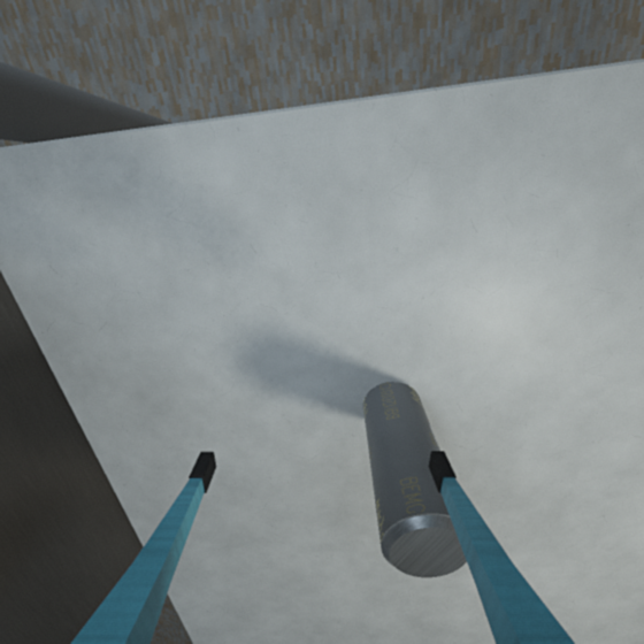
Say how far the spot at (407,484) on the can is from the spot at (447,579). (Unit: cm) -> 33.4 centimeters
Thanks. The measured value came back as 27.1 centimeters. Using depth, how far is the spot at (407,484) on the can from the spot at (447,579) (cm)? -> 27.1 centimeters
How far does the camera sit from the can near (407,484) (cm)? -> 15.7 centimeters
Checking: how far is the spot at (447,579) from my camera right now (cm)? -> 33.3 centimeters
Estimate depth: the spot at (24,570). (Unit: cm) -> 36.5 centimeters
